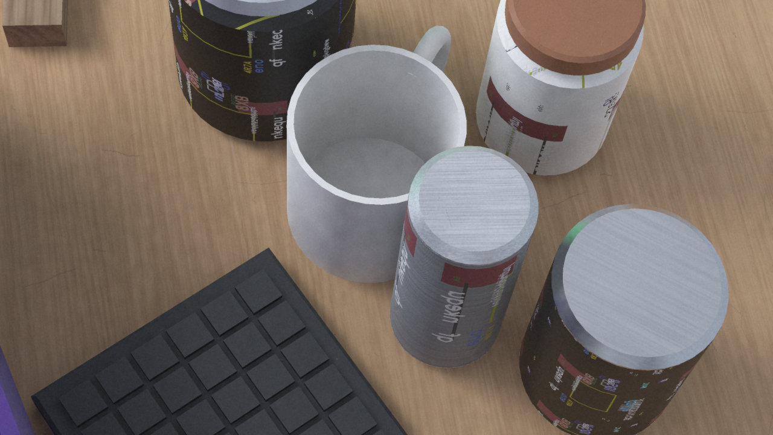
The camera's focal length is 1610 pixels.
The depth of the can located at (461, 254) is 0.638 metres.
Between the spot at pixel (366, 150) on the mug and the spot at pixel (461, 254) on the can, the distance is 0.172 metres.
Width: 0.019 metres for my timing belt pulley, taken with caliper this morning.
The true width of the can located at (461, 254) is 0.051 metres.
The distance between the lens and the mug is 0.799 metres.
